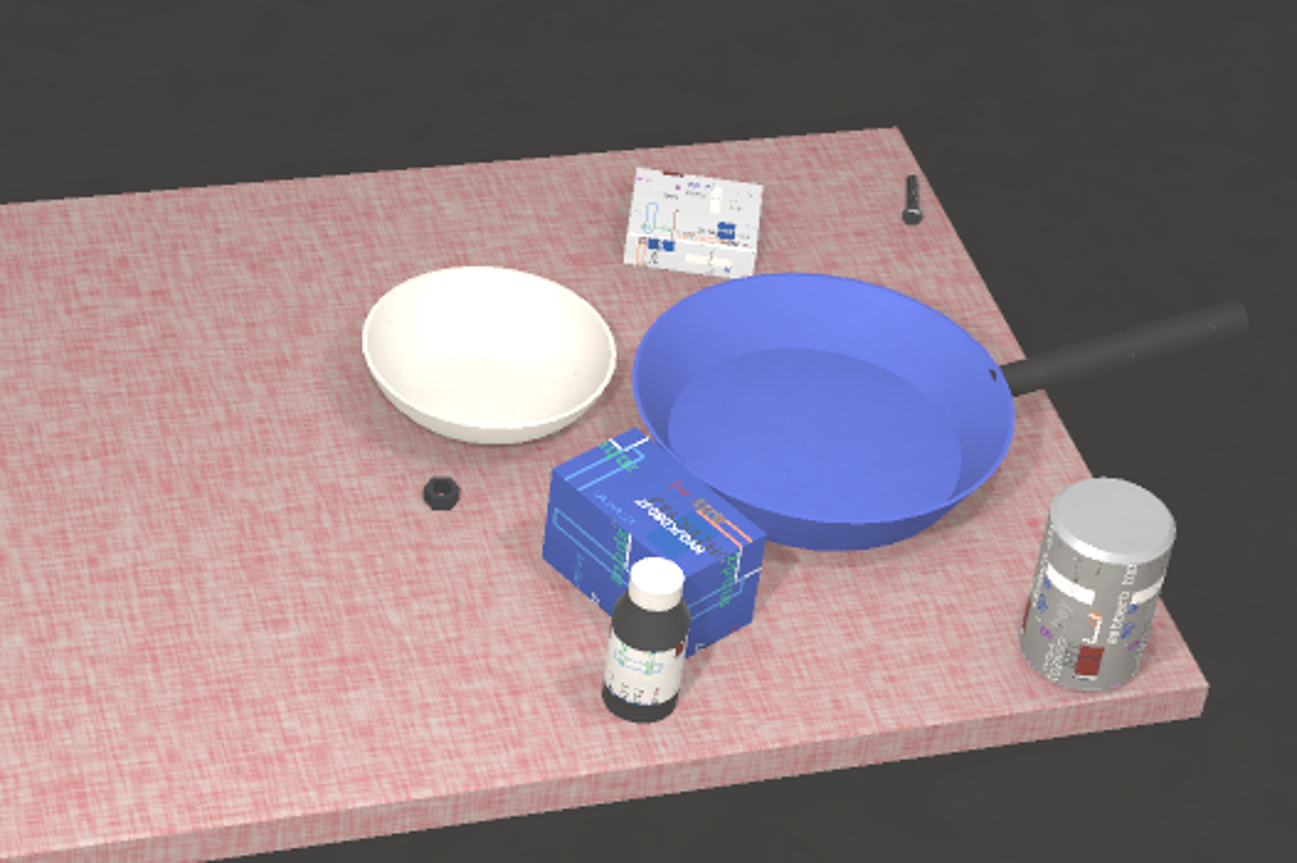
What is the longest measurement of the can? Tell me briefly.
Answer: Approximately 0.4ft.
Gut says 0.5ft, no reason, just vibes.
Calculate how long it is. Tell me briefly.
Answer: Looks like 0.4ft.
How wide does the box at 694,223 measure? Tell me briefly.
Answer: About 0.3ft across.
